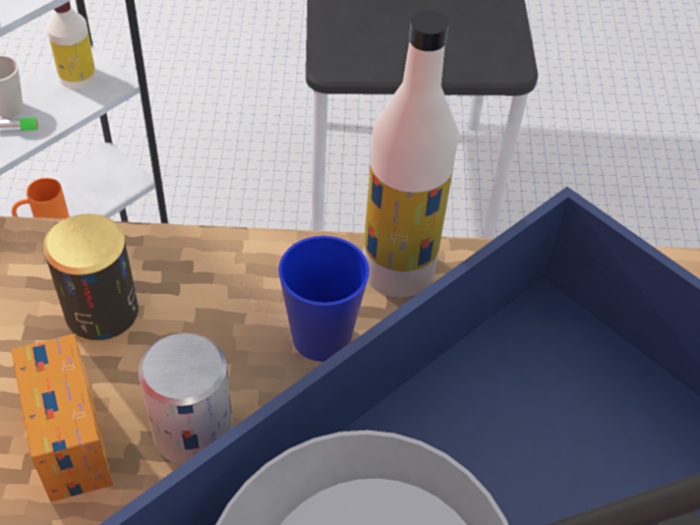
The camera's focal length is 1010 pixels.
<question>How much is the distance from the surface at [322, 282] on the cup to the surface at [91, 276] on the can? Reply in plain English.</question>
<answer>Somewhere around 8.7 inches.</answer>
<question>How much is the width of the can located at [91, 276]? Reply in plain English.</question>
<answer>2.8 inches wide.</answer>
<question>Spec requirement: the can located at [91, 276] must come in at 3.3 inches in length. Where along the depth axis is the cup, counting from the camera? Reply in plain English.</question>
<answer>It's 38.2 inches away.</answer>
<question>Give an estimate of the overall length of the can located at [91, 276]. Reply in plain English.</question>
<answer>Probably 4.9 inches.</answer>
